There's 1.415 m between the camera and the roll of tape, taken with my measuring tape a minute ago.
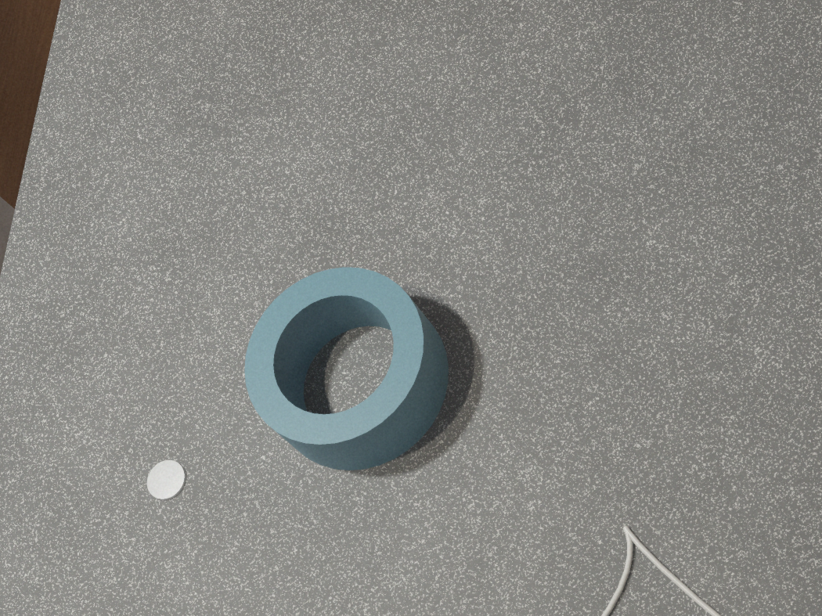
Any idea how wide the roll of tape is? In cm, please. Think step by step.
Depth ~ 141.5 cm (from the question)
Opposite edges: (276, 431), (417, 307)
Size in pixels = sqrt((417 - 276)**2 + (431 - 307)**2) = 188 px
Focal length ~ 1780 px
Actual size = depth * size in pixels / focal length = 141.5 * 188 / 1780 = 14.9 cm
